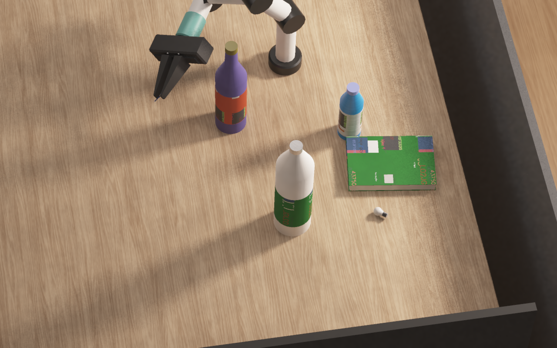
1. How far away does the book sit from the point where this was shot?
Close to 4.92 meters.
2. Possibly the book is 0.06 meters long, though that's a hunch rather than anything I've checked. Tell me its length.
I make the book about 0.21 meters.
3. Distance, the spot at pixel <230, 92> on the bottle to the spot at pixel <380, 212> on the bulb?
The distance is about 0.45 meters.
